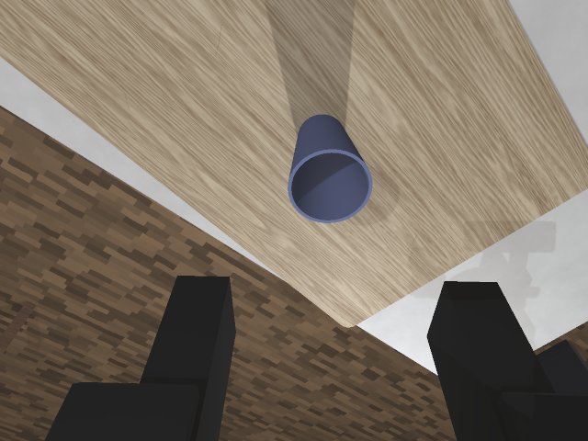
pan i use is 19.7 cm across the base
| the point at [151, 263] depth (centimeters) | 151.9 |
